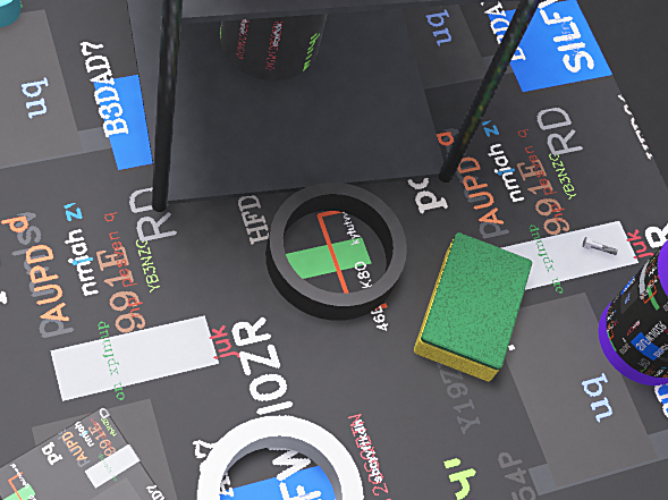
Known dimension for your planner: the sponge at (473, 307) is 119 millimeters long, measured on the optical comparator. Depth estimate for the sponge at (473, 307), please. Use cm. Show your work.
Actual size = 11.9 cm (your figure)
Edge pixels: (454, 367), (495, 246)
Size in the image = √((495 − 454)² + (367 − 246)²) = 128 px
Focal length ≈ 1190 px
Distance from the camera = focal length × actual size ÷ size in the image = 1190 × 11.9 ÷ 128 = 110.6 cm
